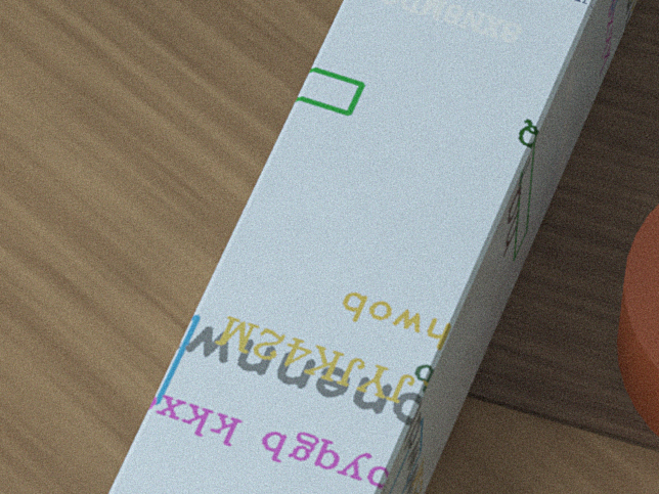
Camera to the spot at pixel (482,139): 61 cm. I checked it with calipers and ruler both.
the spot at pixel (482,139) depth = 61 cm.
